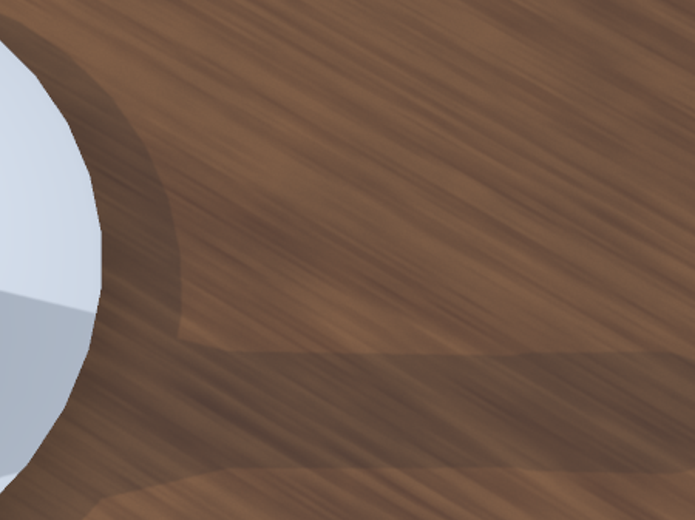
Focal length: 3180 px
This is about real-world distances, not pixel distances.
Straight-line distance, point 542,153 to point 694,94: 2 inches.
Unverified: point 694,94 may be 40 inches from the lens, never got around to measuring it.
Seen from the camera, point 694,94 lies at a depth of 44 inches.
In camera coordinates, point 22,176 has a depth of 42 inches.
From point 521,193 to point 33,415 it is 7 inches.
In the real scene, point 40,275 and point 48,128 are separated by 2 inches, point to point.
